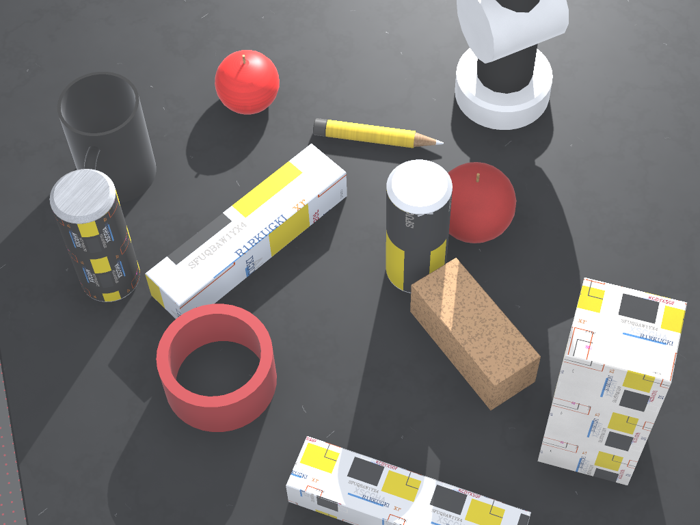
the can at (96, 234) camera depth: 105.5 cm
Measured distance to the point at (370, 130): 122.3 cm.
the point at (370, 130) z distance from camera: 122.3 cm
